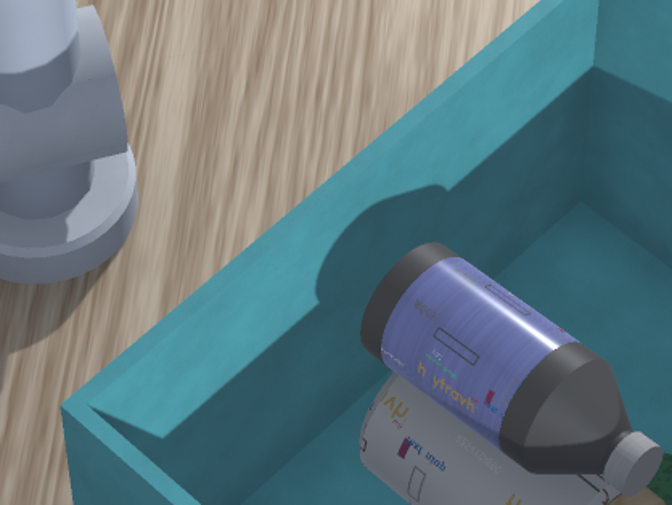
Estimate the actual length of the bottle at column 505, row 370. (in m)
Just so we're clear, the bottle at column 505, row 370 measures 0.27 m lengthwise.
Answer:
0.27 m
